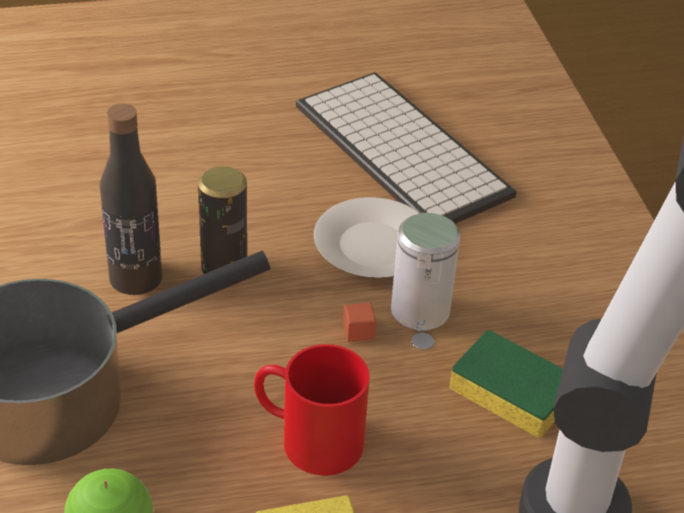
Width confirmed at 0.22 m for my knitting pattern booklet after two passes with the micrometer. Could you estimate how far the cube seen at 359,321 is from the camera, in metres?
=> 1.43 m.
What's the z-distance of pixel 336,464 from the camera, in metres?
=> 1.3 m.
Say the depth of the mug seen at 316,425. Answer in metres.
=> 1.26 m.
